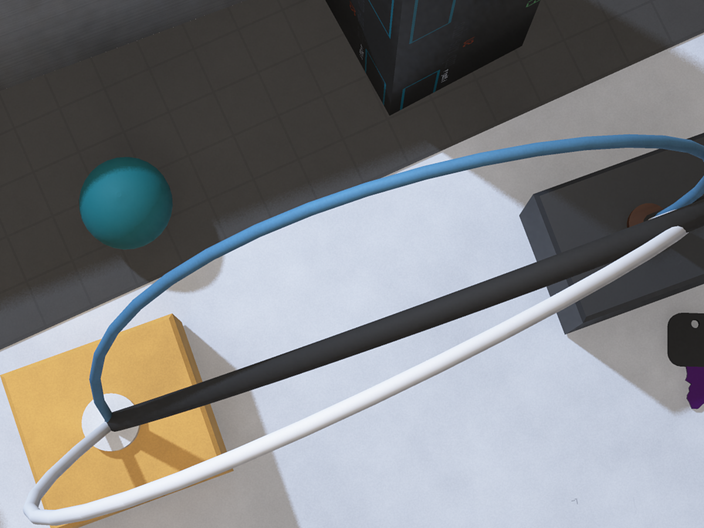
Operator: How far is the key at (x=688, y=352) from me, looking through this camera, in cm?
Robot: about 70.3 cm
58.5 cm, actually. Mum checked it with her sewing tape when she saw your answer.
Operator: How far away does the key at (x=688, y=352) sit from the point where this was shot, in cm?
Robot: 58.5 cm
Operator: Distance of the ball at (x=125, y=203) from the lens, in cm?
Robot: about 55.9 cm
